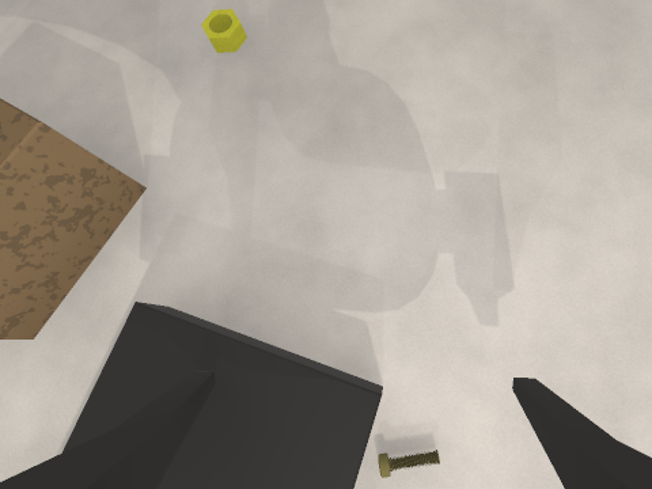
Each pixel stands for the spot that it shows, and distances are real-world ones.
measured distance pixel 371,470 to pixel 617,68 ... 21.9 cm
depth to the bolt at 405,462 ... 12.8 cm
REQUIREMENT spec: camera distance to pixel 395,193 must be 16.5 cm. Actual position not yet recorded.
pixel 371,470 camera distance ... 13.4 cm
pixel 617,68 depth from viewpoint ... 16 cm
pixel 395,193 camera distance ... 16.3 cm
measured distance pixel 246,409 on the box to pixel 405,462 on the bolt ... 6.2 cm
